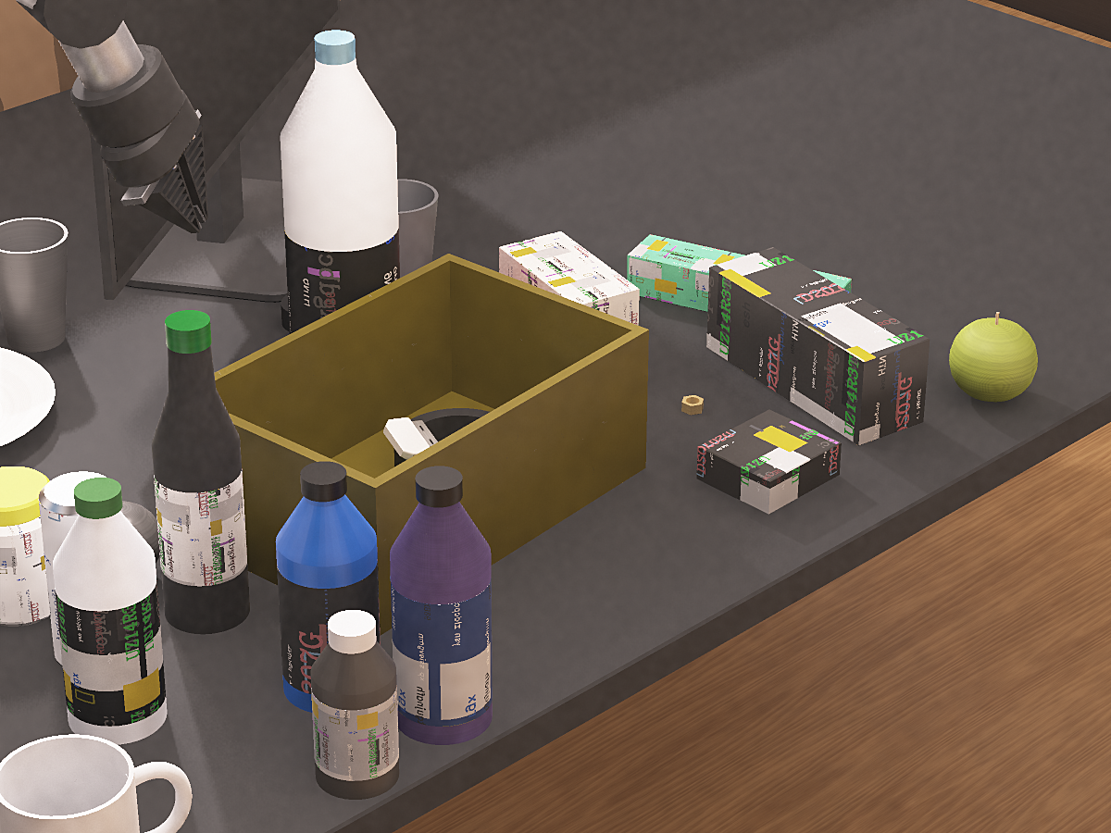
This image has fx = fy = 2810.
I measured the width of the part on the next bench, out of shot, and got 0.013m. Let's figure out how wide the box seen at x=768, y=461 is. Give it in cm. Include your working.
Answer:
Depth ≈ 212.8 cm
Opposite edges: (716, 437), (819, 485)
Size in the image = sqrt((819 - 716)^2 + (485 - 437)^2) = 114 px
True size = depth * size in the image / focal length = 212.8 * 114 / 2810 = 8.6 cm
